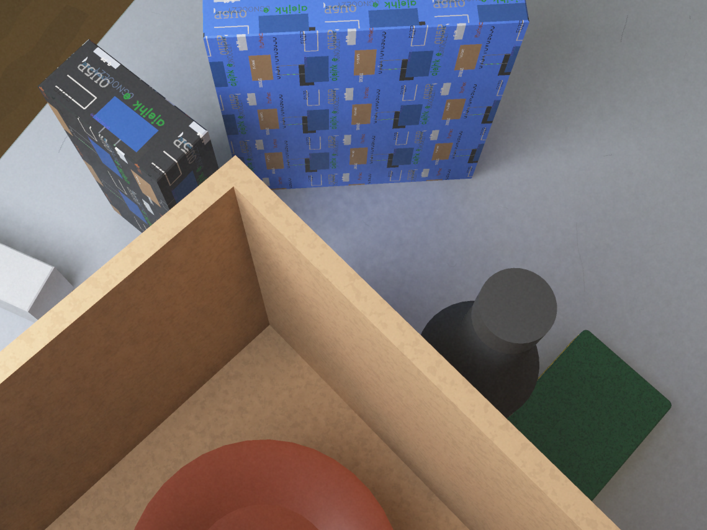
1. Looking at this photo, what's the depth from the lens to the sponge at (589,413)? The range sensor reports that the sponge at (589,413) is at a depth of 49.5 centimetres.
49.5 centimetres
